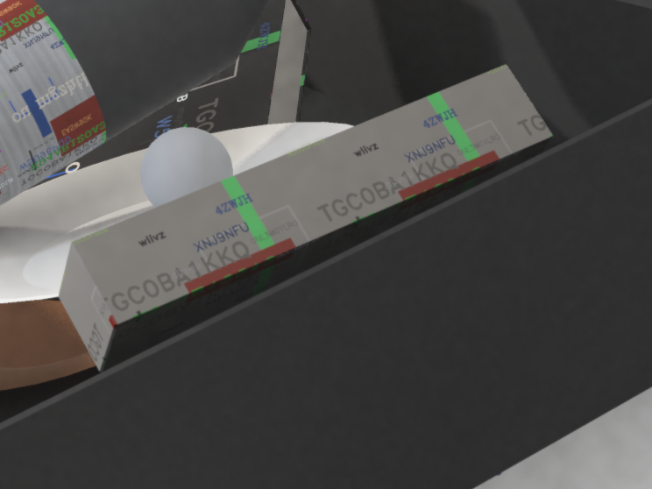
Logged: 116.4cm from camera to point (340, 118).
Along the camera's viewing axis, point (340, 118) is 116.4cm out.
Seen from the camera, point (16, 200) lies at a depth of 96.2cm.
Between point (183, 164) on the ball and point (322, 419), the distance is 18.6cm.
